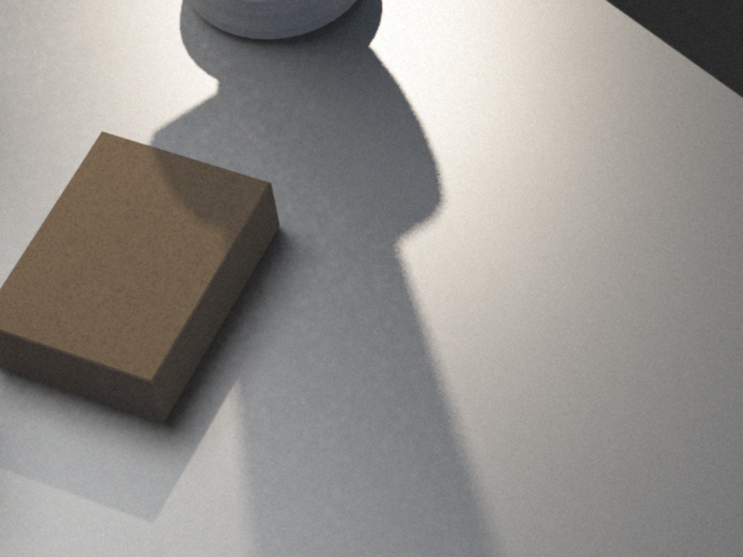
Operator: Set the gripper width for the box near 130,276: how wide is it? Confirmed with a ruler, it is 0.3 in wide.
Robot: I think there's been a mix-up: it looks like 0.3 ft, not 0.3 in.
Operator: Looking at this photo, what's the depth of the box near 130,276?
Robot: 4.1 ft
